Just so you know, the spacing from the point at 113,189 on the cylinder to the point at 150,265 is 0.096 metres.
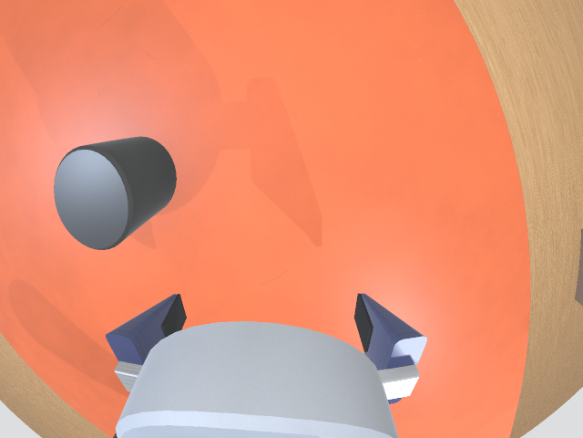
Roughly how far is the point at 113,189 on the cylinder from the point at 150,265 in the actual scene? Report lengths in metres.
0.096 metres

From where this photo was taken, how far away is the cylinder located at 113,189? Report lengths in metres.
0.107 metres

